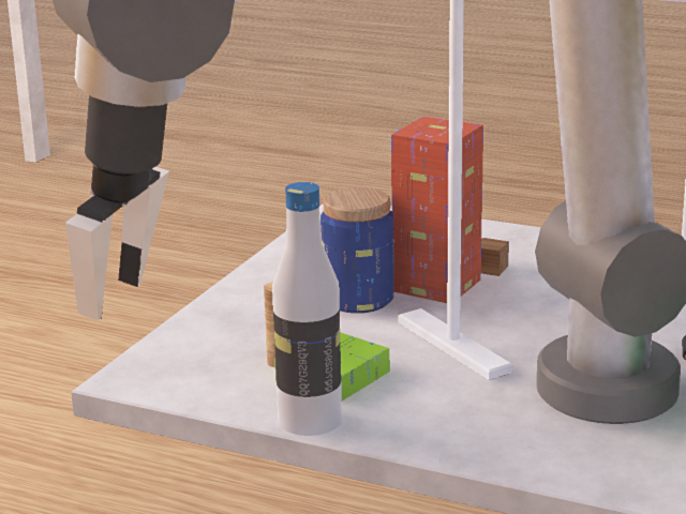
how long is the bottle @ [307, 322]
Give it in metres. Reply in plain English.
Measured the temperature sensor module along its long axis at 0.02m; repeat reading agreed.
It comes to about 0.24m.
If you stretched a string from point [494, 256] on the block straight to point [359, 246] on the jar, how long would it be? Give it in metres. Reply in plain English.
Around 0.19m, point to point.
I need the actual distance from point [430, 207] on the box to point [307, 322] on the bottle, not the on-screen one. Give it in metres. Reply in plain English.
It comes to 0.32m.
